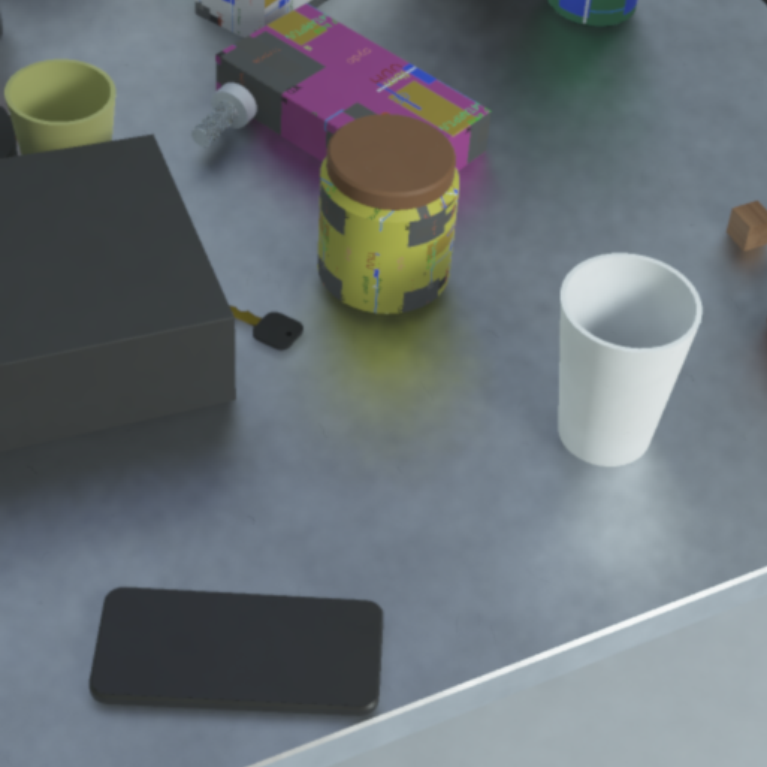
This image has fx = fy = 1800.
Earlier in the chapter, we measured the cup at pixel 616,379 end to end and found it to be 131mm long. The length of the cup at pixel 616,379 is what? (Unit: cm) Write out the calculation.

Actual size ~ 13.1 cm (as stated)
No estimate is needed, so the answer is 13.1 cm.
